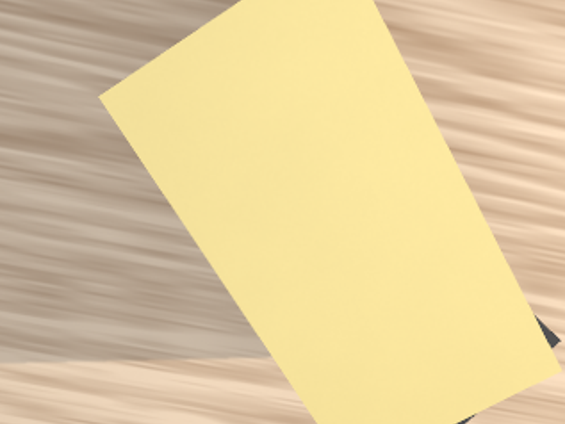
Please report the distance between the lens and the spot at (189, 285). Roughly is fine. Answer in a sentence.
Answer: The distance from the camera to the spot at (189, 285) is 18 centimetres.
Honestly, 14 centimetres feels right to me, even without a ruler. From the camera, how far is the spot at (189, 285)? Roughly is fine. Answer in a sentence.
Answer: In camera coordinates, the spot at (189, 285) has a depth of 18 centimetres.
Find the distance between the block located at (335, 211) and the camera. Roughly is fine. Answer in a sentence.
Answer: The range from the camera to the block located at (335, 211) is 12 centimetres.
